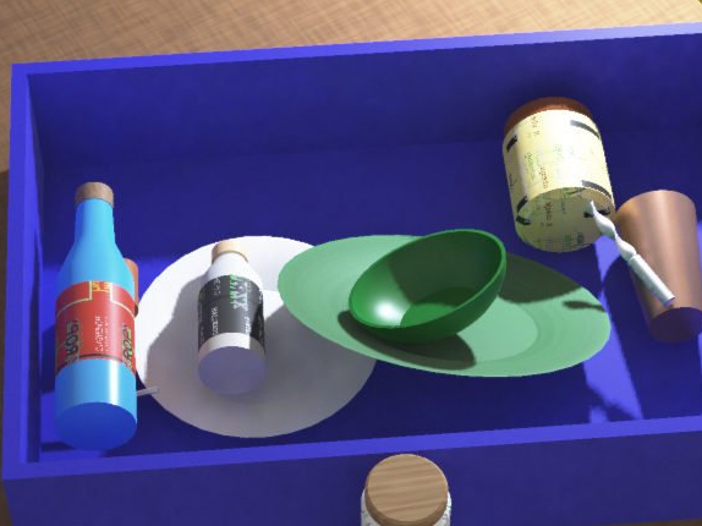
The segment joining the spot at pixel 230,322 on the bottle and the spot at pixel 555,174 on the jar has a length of 1 ft.
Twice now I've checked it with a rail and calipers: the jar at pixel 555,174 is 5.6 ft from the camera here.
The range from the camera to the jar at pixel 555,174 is 5.6 ft.
